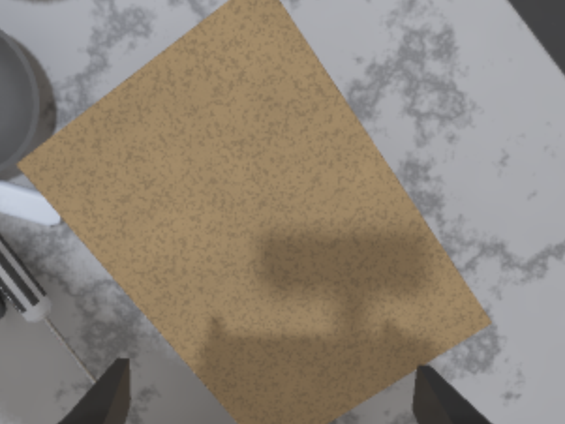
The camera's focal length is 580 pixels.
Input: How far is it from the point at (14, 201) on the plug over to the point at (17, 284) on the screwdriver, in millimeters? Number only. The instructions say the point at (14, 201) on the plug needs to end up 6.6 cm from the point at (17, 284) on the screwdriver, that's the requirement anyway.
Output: 48
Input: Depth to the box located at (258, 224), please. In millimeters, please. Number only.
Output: 286
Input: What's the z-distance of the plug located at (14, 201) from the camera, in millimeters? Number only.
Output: 317
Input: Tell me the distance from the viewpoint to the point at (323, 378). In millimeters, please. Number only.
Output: 315
